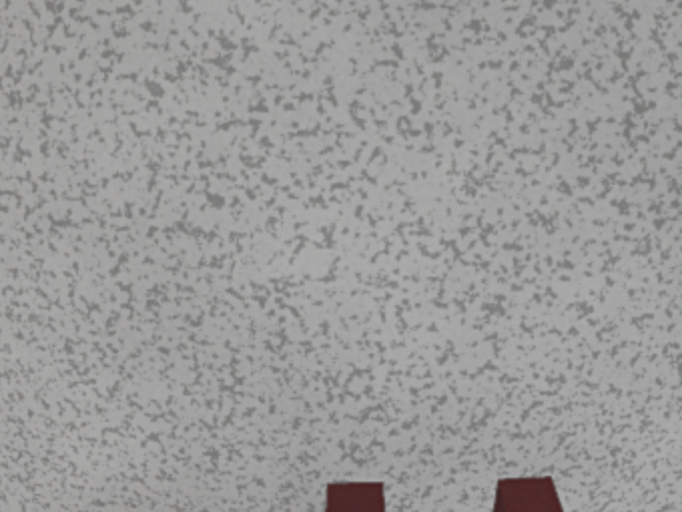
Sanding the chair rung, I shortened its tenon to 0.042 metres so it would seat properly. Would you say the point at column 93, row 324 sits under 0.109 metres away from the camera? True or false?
True.

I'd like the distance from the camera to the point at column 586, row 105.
0.076 metres.

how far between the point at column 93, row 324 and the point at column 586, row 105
0.07 metres.

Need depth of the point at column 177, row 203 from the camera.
0.083 metres.

